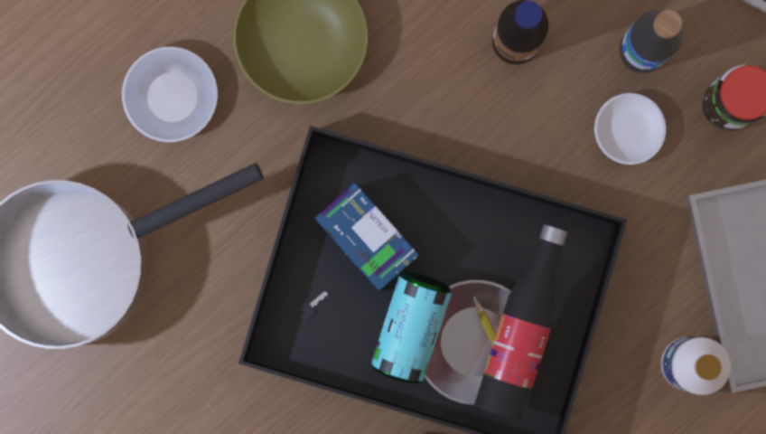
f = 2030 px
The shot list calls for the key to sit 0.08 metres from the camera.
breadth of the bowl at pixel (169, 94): 0.12 metres.
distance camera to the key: 2.51 metres.
